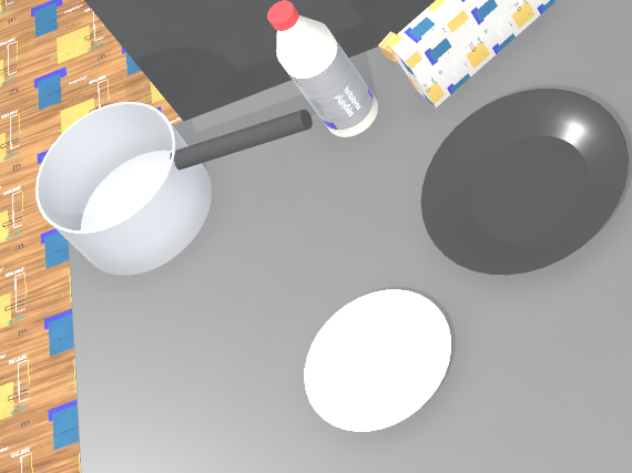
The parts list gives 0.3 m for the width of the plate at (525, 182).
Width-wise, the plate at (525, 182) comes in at 0.3 m.
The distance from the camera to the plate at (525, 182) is 2.9 m.
